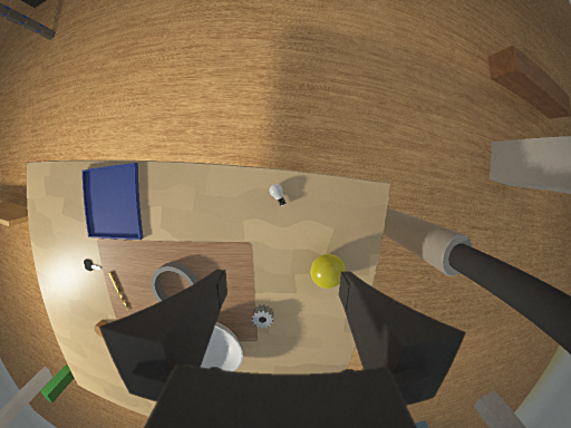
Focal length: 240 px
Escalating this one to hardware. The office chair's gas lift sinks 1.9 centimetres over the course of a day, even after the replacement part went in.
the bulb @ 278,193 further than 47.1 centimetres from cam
No
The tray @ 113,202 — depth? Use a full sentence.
The z-distance from the camera to the tray @ 113,202 is 37.9 centimetres.
